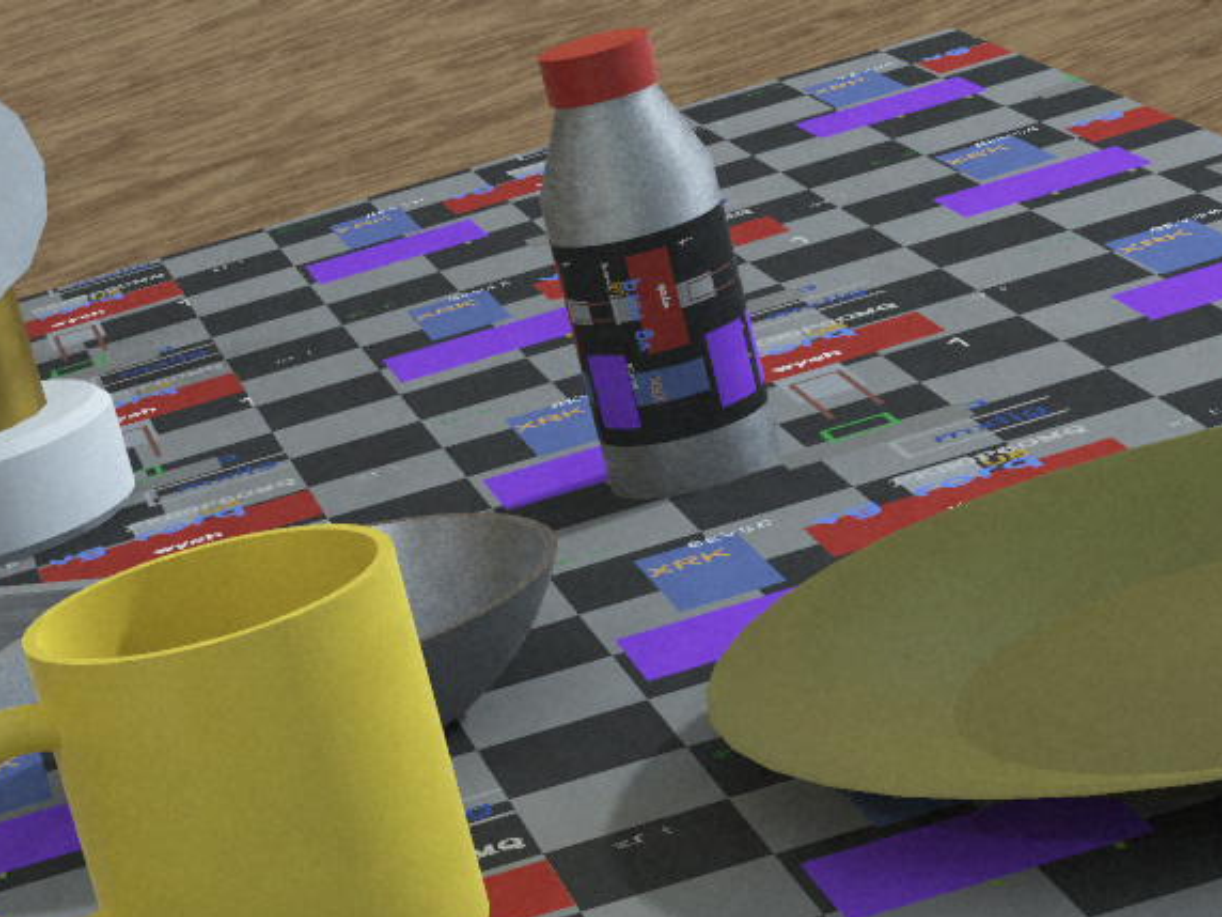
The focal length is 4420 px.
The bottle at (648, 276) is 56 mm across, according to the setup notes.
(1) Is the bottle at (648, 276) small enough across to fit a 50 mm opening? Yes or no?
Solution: No
